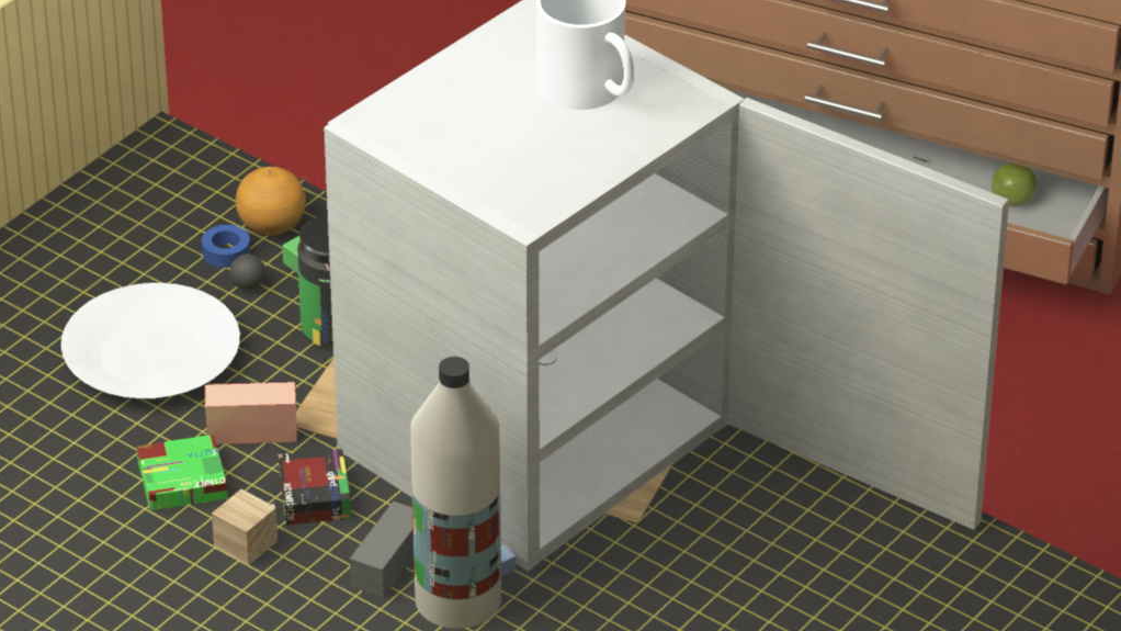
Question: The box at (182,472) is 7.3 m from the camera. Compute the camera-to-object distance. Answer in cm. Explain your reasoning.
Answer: Depth = 730.0 cm (given)
No estimate is needed, so the answer is 730.0 cm.
